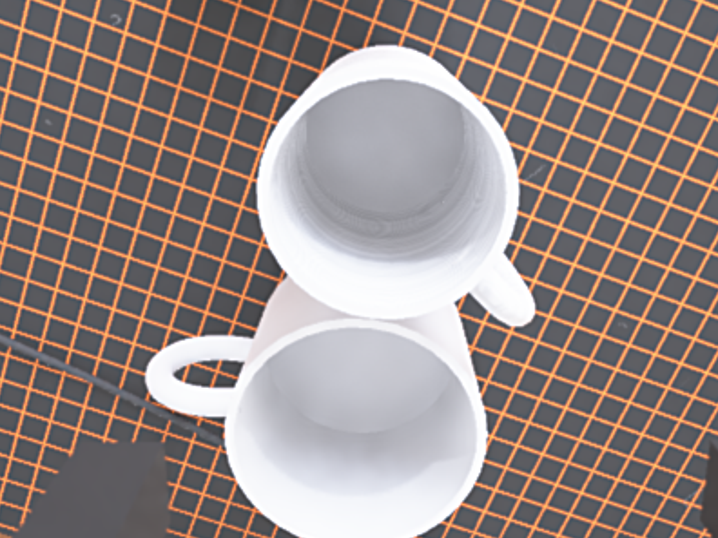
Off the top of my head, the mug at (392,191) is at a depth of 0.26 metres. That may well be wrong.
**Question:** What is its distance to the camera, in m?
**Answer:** 0.302

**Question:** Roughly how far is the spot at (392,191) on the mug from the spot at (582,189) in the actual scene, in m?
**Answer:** 0.08

